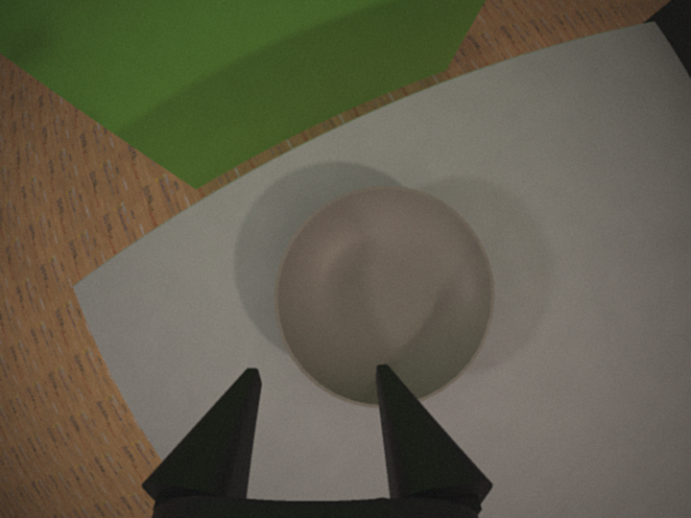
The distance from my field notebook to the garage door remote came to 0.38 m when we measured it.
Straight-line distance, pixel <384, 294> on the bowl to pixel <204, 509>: 0.257 m.
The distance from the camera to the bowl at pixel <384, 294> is 0.305 m.
